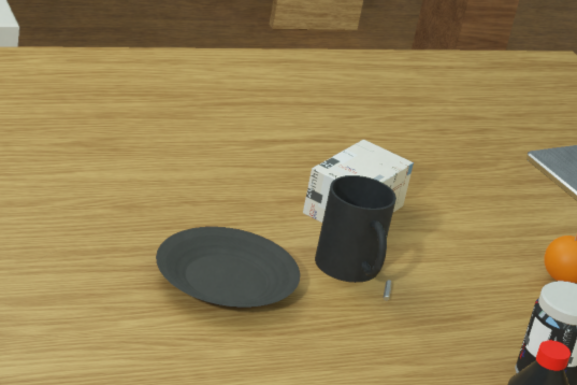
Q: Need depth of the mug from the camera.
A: 1.71 metres
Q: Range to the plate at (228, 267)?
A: 1.72 metres
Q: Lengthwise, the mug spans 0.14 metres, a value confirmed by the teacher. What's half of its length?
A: 0.07 metres
